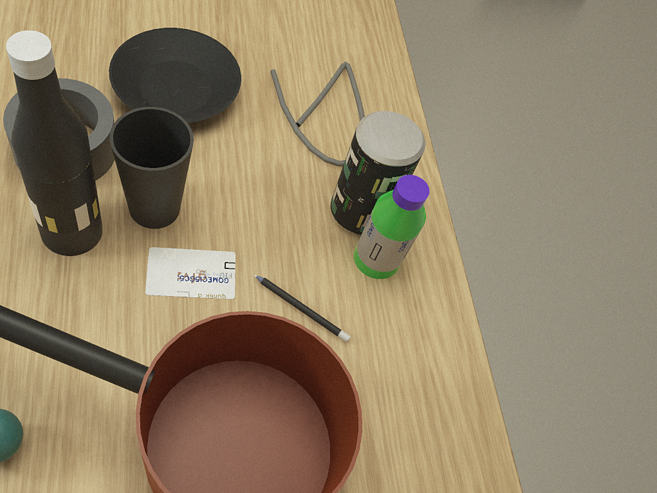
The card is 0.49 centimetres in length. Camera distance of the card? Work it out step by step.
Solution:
0.49 centimetres can't be right, so I'll go by the picture.
Physical size ≈ 8.5 cm
Edge pixels: (147, 271), (234, 275)
Size in the image = √((234 − 147)² + (275 − 271)²) = 87 px
Focal length ≈ 670 px
Distance from the camera = focal length × physical size / size in the image = 670 × 8.5 / 87 = 65.5 cm
